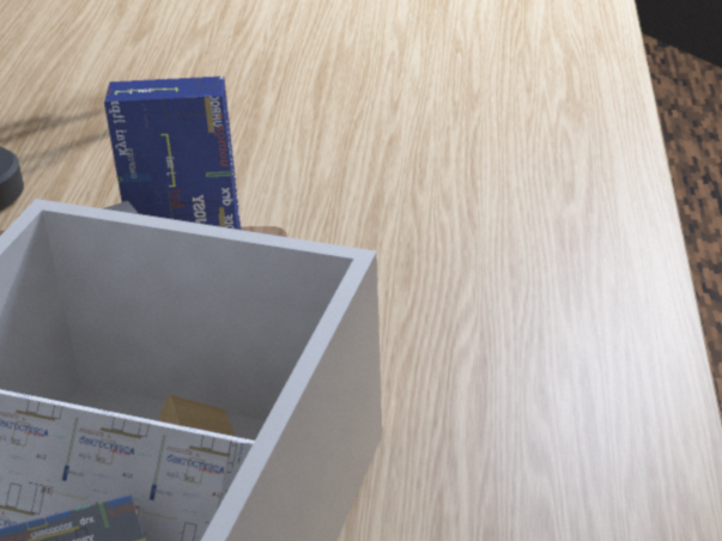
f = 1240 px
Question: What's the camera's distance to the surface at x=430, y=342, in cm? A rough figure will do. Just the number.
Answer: 103

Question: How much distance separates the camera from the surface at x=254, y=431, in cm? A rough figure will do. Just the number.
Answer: 94

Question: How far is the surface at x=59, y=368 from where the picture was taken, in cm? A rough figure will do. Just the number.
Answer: 95

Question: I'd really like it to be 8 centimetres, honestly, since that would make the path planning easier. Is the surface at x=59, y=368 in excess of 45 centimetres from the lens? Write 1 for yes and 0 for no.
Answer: 1

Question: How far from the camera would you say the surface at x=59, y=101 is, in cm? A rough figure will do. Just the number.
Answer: 139

